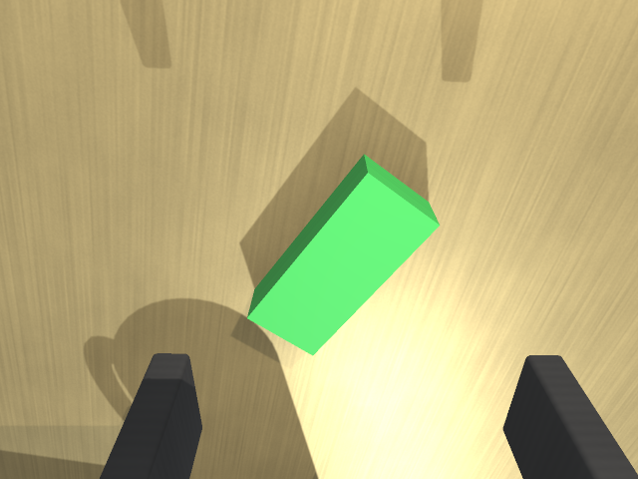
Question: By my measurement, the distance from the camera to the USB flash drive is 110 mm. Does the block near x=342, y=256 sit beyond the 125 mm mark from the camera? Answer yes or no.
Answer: yes

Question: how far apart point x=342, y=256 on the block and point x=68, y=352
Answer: about 133 mm

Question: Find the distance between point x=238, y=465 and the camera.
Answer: about 229 mm

